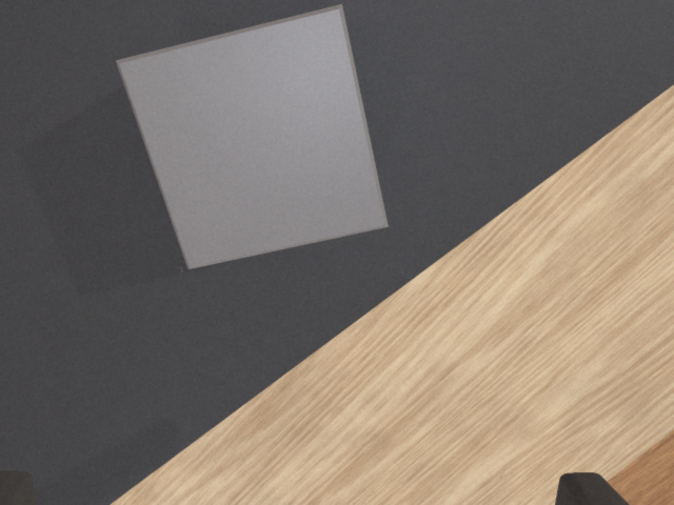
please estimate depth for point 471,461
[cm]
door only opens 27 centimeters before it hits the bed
25.6

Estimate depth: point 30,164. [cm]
21

